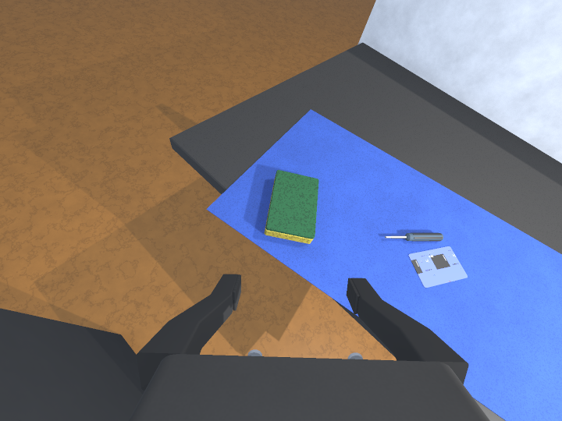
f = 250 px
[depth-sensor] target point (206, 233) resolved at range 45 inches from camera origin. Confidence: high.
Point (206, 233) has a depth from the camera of 45 inches.
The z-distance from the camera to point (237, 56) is 75.2 inches.
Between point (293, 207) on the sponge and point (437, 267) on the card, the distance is 9.9 inches.
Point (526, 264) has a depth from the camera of 17 inches.
